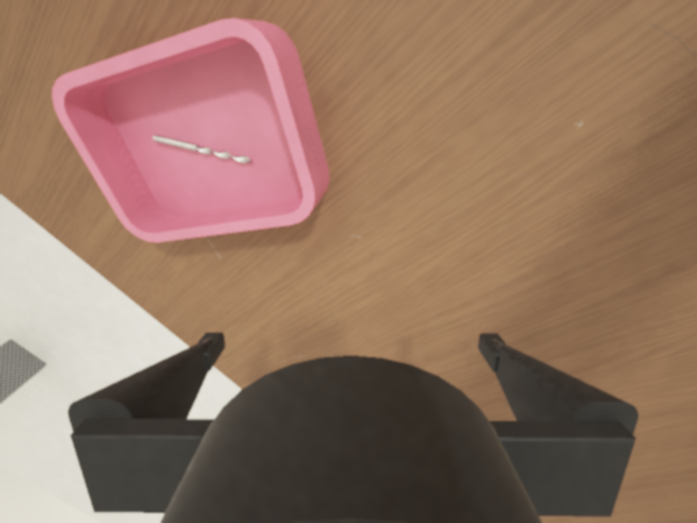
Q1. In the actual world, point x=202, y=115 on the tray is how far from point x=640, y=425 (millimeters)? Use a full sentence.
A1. The direct distance between point x=202, y=115 on the tray and point x=640, y=425 works out to 408 mm.

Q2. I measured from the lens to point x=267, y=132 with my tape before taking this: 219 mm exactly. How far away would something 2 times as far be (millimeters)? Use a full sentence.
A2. It works out to 438 mm.

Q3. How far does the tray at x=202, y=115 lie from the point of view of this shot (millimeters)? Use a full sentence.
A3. The tray at x=202, y=115 sits 222 mm from the camera.

